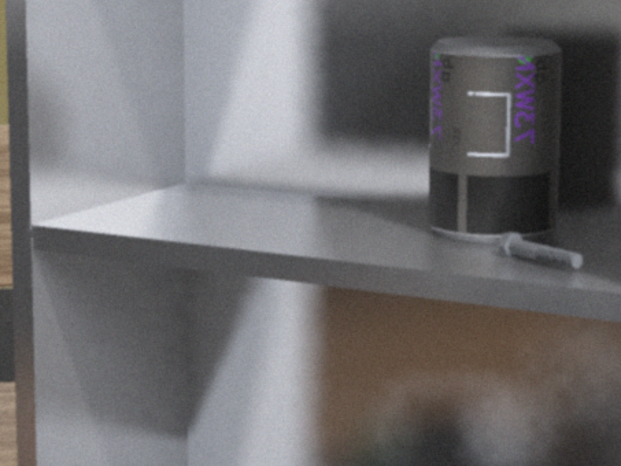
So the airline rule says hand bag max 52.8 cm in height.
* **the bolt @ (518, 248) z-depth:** 101.9 cm.
